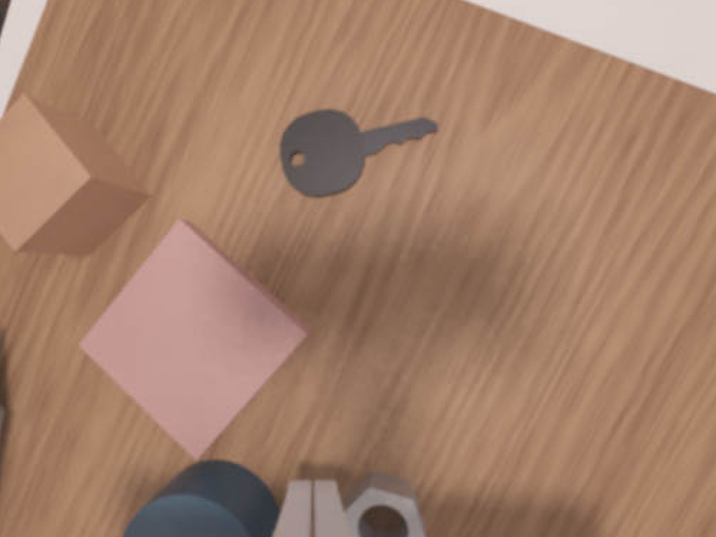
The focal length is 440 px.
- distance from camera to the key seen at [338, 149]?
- 120 mm
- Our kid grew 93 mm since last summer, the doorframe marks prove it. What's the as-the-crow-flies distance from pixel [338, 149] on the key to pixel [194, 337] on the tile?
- 64 mm
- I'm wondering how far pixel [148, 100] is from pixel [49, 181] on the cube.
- 41 mm
